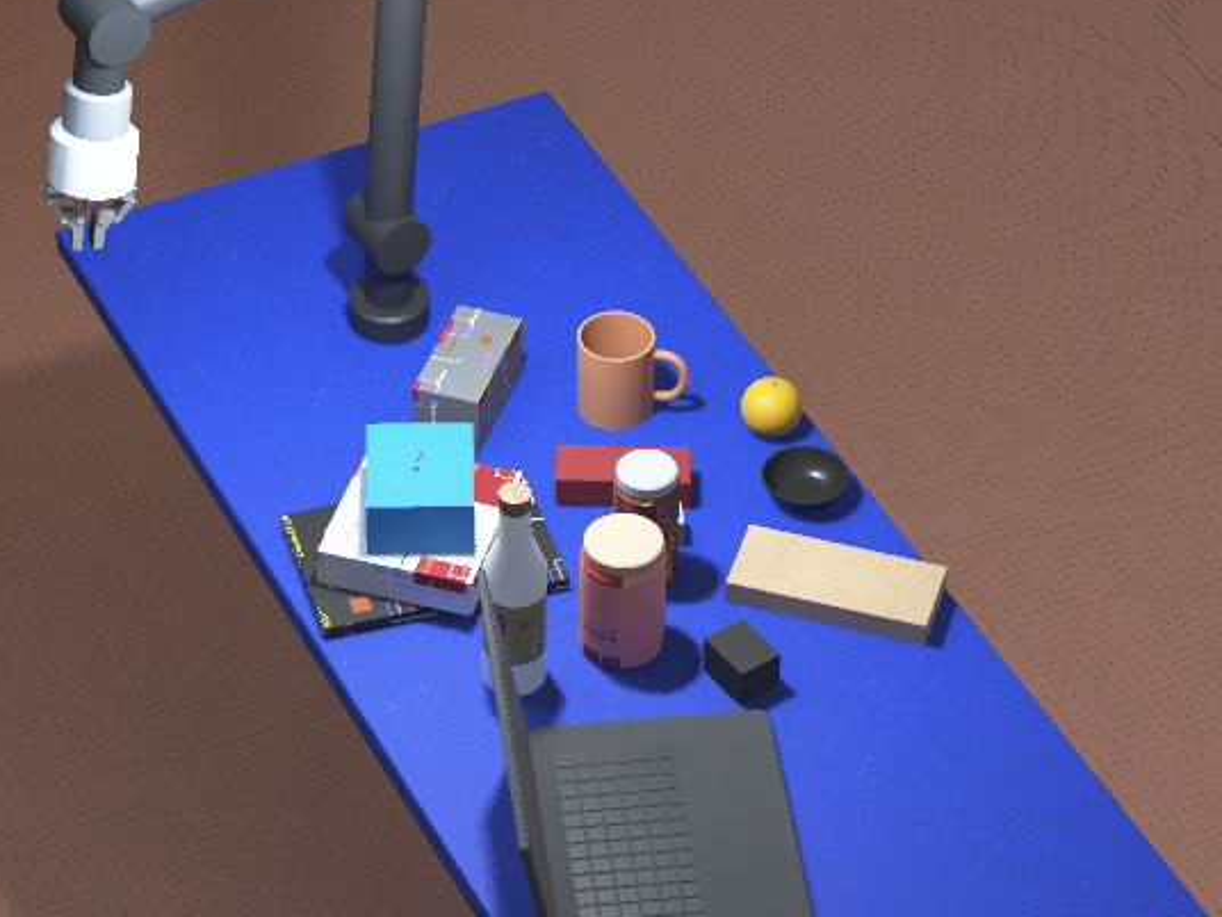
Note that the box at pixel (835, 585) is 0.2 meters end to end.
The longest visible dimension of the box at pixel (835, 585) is 0.2 meters.
